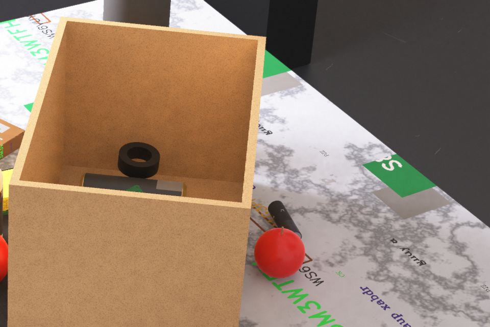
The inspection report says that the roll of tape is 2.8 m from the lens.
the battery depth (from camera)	2.8 m.
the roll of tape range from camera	2.8 m.
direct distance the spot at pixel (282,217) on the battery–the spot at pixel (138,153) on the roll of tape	0.3 m.
